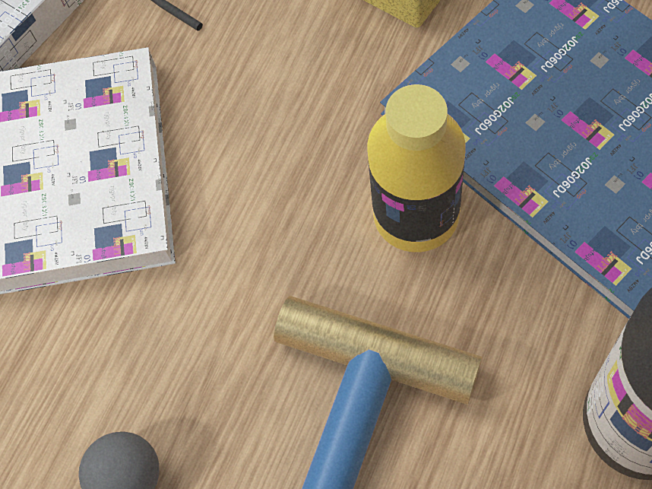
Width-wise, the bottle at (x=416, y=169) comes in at 4.9 cm.
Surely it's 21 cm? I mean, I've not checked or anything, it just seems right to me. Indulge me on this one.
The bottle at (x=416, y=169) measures 4.9 cm across.
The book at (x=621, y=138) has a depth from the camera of 59.8 cm.
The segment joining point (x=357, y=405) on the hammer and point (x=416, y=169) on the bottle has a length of 12.6 cm.
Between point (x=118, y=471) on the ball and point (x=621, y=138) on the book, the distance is 33.5 cm.
